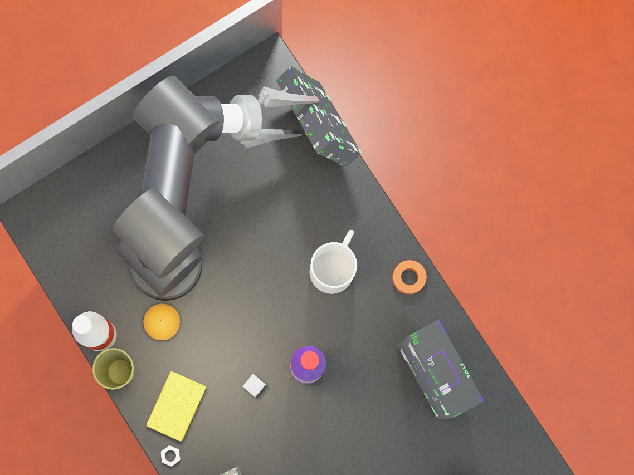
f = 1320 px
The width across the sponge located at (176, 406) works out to 0.2 ft.
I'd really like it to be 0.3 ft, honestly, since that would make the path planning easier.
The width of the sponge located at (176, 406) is 0.2 ft.
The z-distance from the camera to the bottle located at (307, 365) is 7.1 ft.
